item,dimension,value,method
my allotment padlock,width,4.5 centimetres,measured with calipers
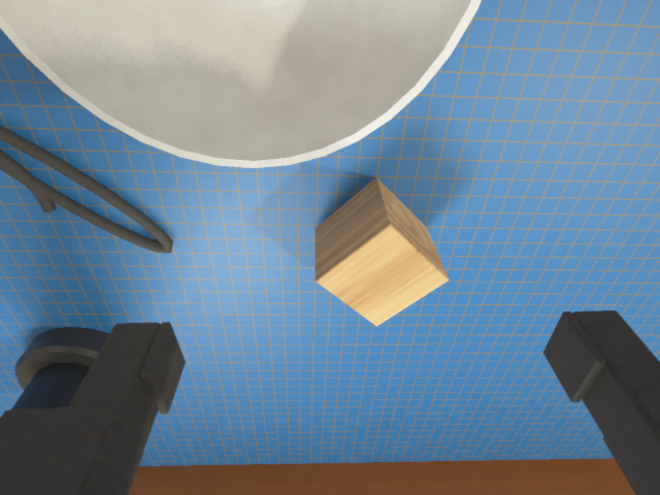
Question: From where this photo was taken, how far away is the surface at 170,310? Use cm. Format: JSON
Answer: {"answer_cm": 27}

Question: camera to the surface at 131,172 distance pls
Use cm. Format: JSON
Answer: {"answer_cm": 20.7}

